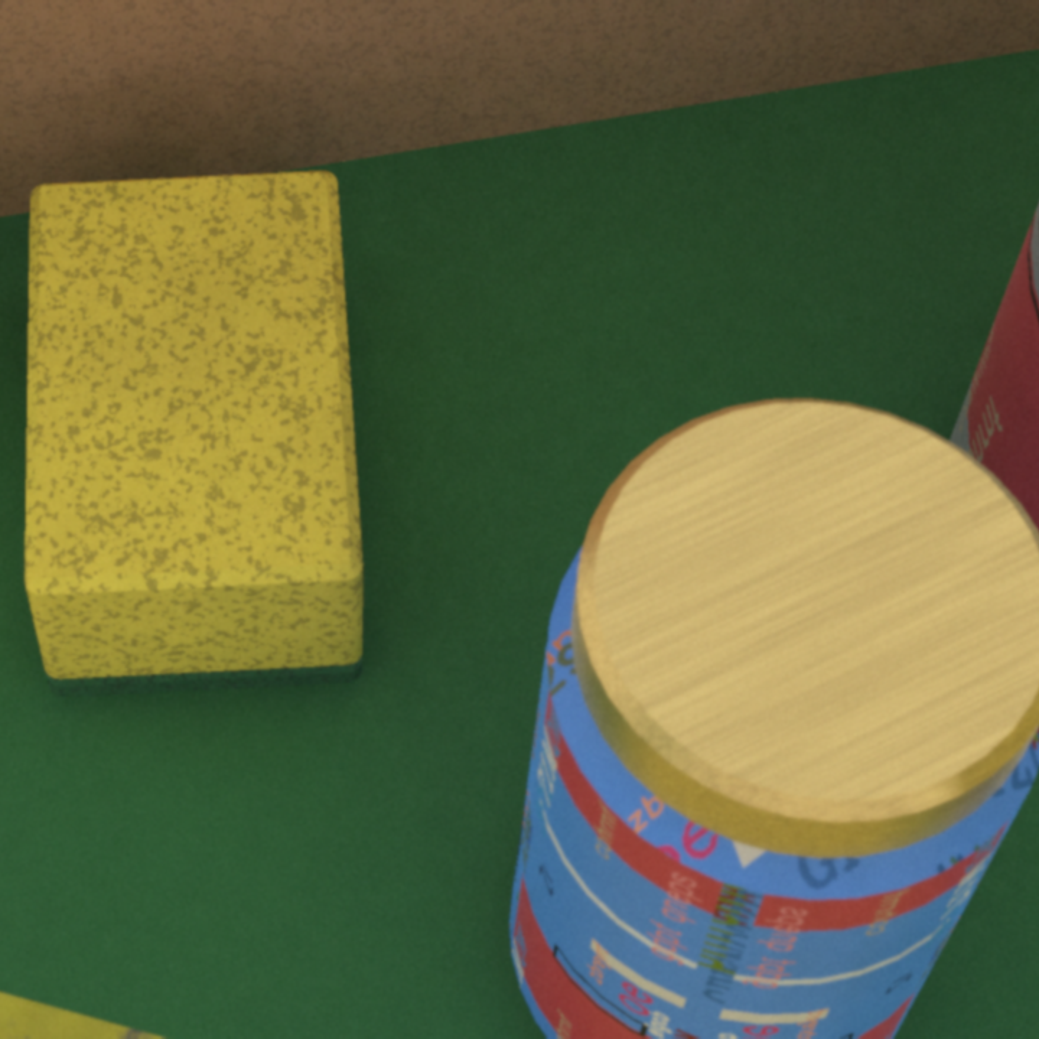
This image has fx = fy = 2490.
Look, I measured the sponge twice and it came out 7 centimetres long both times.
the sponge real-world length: 7 centimetres
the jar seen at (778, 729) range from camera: 23 centimetres
